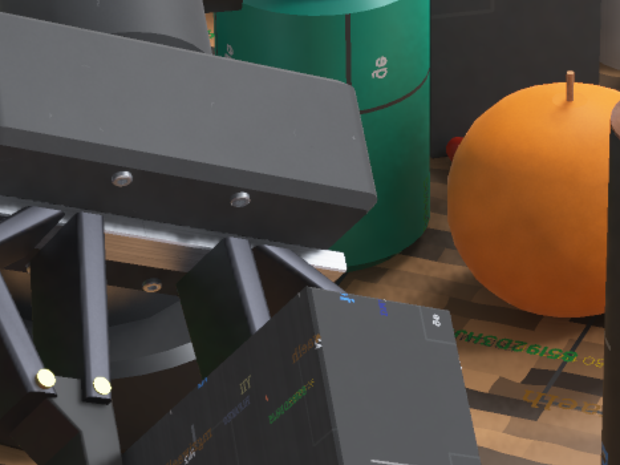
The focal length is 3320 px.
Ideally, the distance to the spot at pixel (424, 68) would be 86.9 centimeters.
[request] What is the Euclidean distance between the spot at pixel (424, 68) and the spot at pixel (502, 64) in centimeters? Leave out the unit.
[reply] 8.2
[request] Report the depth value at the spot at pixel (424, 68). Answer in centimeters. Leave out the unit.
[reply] 114.4
